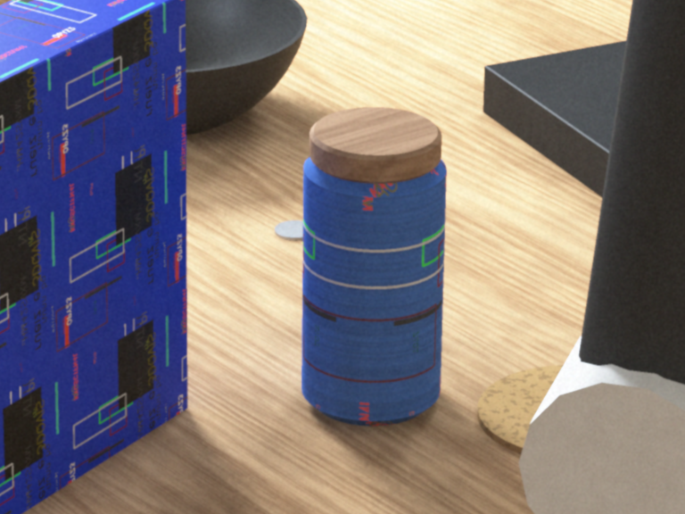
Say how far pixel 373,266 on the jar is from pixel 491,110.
approx. 1.4 feet
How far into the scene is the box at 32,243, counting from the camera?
approx. 5.4 feet
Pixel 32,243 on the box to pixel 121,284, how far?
approx. 0.3 feet
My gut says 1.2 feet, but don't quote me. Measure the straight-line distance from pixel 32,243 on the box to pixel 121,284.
approx. 0.3 feet
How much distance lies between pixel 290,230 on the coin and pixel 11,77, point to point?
approx. 1.3 feet
